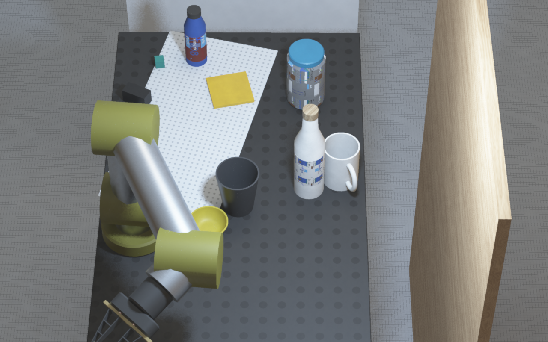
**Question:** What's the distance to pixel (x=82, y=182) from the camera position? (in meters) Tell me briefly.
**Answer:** Estimated at 4.29 m.

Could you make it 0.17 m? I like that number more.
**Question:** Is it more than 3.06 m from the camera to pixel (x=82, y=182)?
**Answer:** Yep.

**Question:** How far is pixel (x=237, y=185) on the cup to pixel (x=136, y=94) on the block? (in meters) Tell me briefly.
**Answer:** My estimate is 0.32 m.

